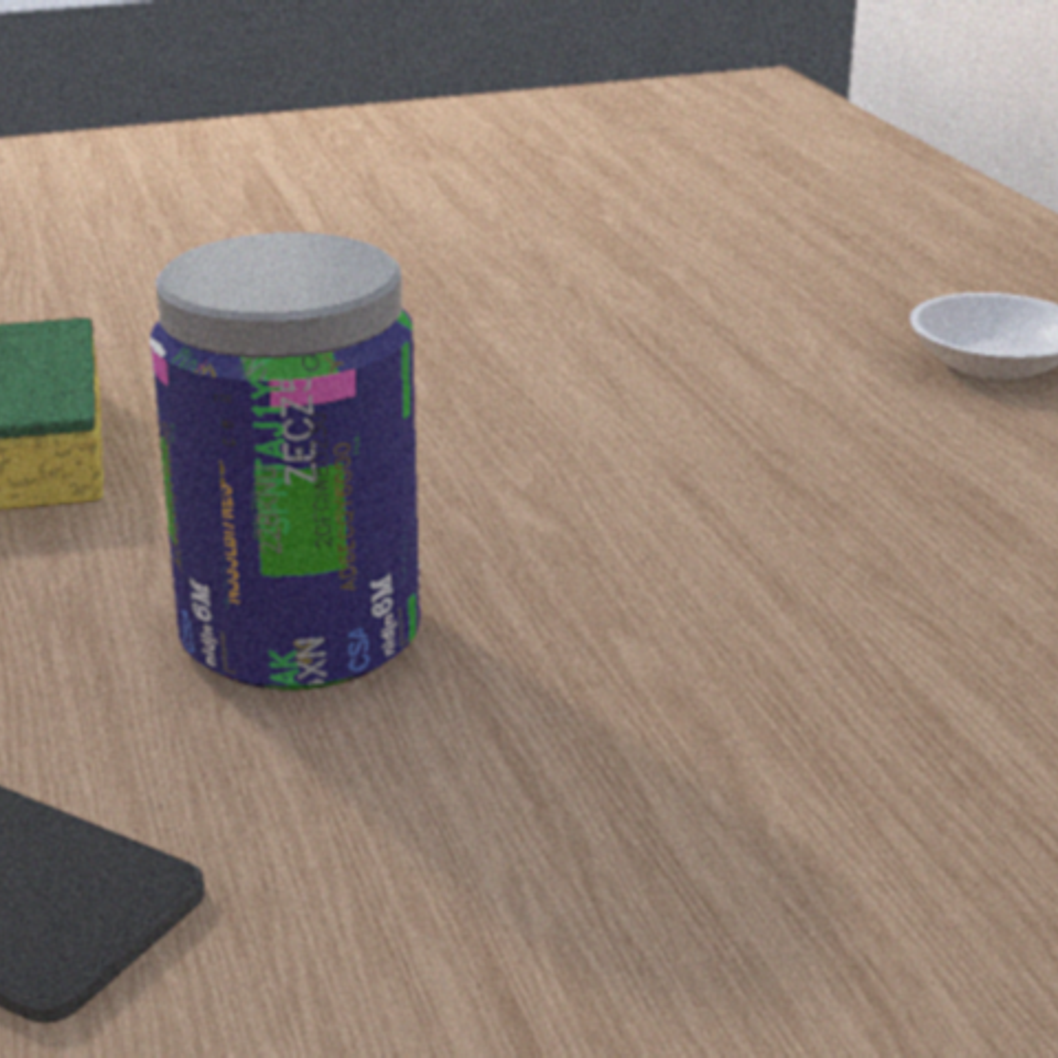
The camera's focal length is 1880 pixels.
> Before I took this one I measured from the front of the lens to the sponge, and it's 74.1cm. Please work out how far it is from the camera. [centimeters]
74.1cm
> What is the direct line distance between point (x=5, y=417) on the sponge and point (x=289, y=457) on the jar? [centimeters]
20.2cm
